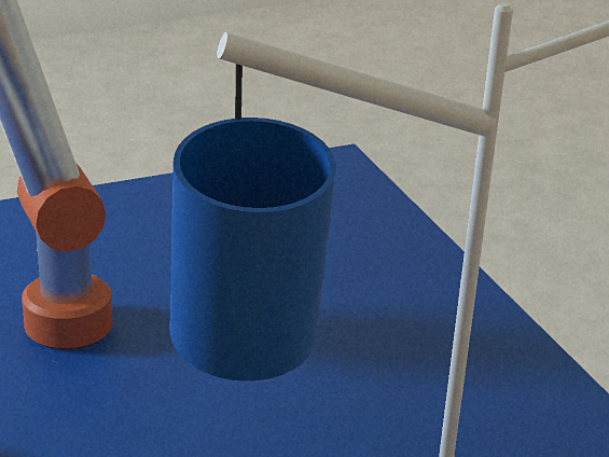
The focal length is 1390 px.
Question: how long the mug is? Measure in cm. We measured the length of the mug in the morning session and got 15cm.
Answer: 15cm

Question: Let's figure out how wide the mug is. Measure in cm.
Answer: 9cm

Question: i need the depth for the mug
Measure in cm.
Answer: 75cm

